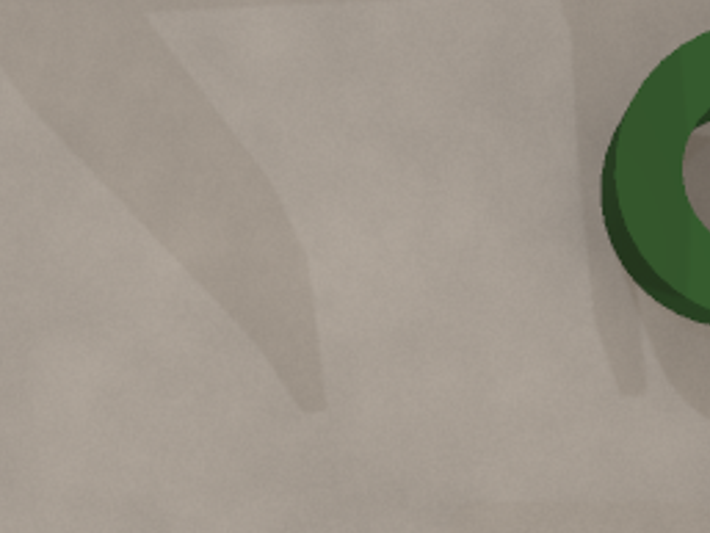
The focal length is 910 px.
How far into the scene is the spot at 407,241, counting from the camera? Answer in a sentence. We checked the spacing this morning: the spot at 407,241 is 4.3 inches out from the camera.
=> The camera is 4.3 inches from the spot at 407,241.
